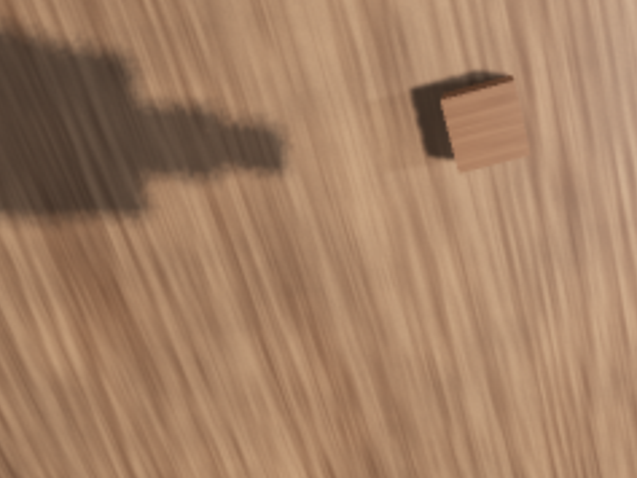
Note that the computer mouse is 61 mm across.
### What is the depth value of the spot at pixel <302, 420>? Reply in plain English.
Its depth is about 315 mm.

